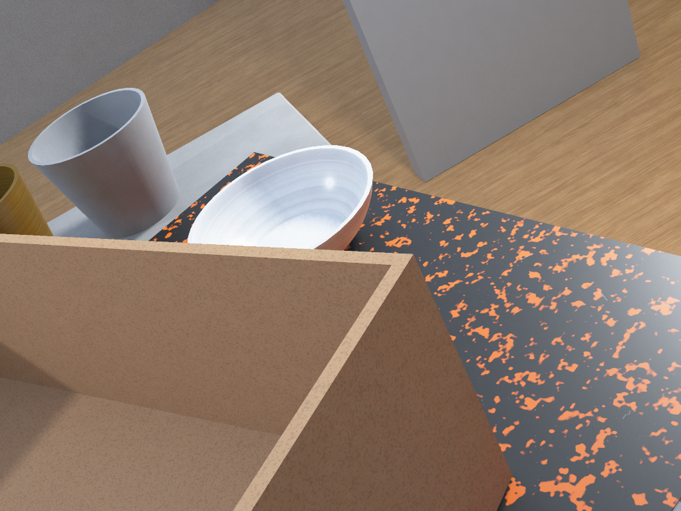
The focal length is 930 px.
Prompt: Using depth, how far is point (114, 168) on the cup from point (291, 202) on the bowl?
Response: 126 millimetres or so.

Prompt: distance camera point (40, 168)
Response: It's 624 millimetres away.

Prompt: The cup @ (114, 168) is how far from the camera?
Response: I'd say 621 millimetres.

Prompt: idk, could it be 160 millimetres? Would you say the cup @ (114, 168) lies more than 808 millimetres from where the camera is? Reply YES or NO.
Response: NO

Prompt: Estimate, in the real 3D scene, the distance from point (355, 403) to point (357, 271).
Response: 53 millimetres or so.

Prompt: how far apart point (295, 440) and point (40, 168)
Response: That's roughly 422 millimetres.

